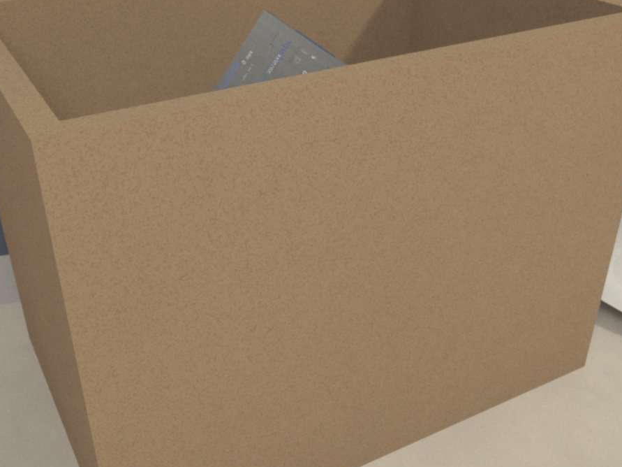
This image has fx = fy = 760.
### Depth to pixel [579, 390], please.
460 millimeters from the camera.

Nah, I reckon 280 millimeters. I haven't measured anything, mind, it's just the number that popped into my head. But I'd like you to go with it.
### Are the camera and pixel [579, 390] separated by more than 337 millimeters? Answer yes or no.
yes

